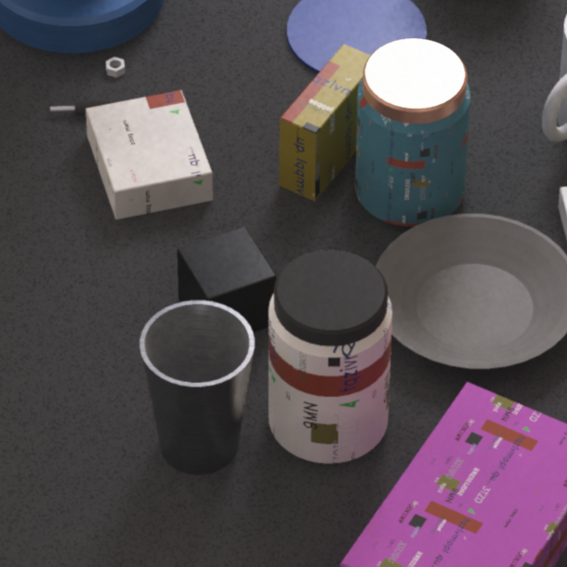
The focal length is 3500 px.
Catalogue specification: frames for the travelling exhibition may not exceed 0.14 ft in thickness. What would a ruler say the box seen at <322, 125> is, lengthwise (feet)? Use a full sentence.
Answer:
The longest visible dimension of the box seen at <322, 125> is 0.3 ft.
